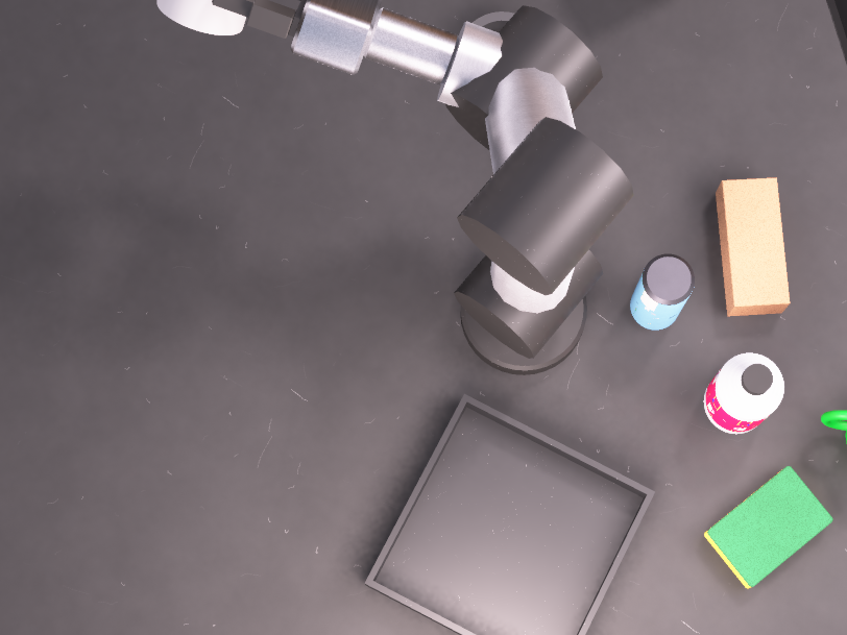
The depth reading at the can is 1.84 meters.
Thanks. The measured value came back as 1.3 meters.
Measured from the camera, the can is 1.3 meters away.
